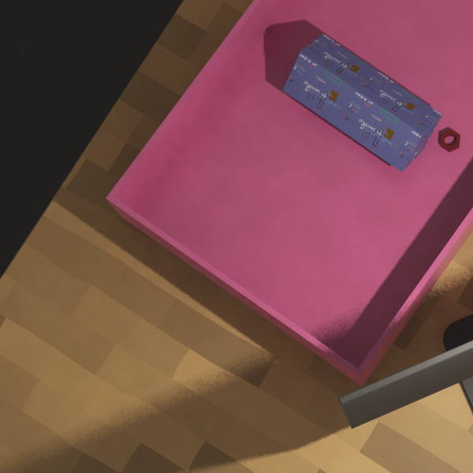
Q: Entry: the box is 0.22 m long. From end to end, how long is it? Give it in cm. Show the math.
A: Real size = 22.0 cm, as given
So the length is 22.0 cm.
